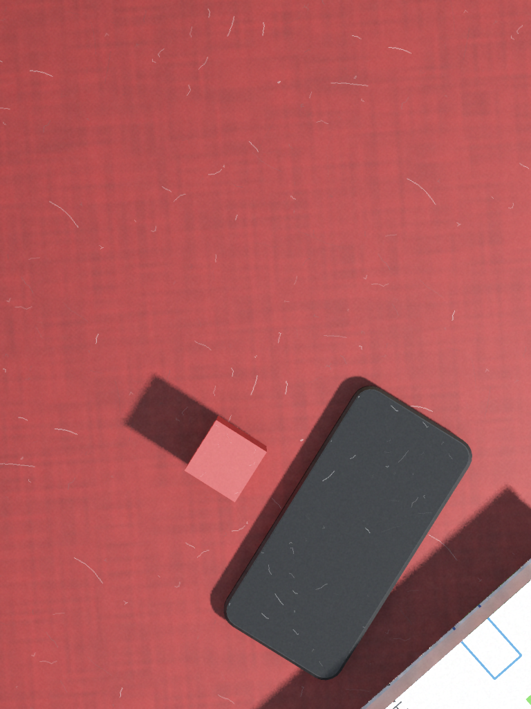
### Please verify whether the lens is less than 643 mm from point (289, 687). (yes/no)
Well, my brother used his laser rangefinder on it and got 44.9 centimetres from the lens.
yes

